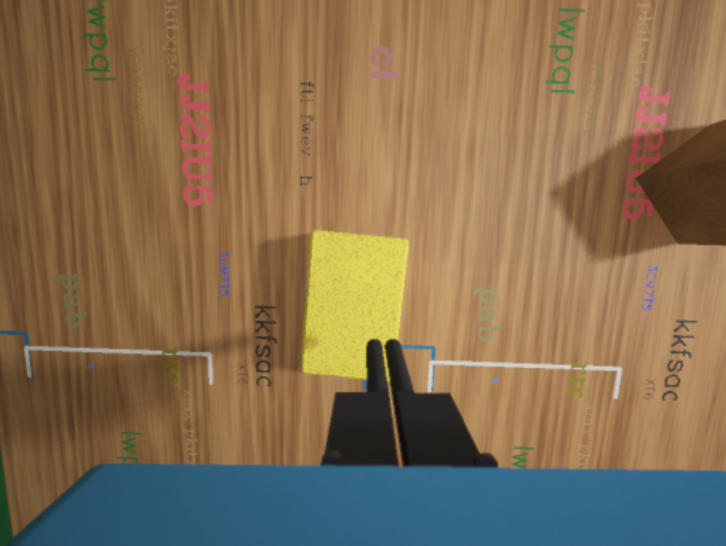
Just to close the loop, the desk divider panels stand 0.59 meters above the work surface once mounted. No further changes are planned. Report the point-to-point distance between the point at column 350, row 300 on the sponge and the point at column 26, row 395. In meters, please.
~0.291 m.
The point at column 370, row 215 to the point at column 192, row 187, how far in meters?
~0.136 m.
